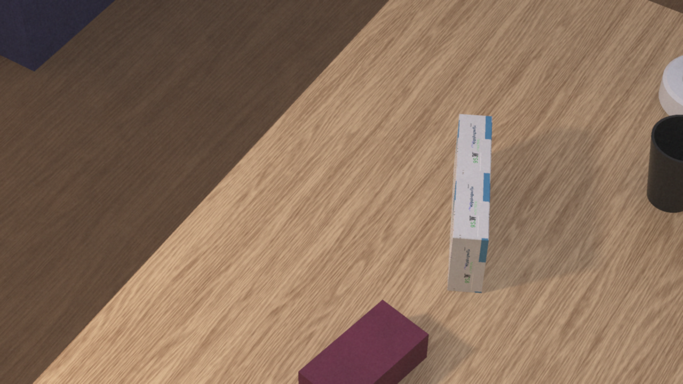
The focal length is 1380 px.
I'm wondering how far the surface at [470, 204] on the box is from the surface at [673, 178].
Around 0.23 m.
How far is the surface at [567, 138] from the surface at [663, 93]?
Around 0.13 m.
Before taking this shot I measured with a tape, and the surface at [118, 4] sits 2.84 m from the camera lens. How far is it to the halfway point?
1.42 m.
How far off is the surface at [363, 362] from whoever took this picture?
Around 1.33 m.
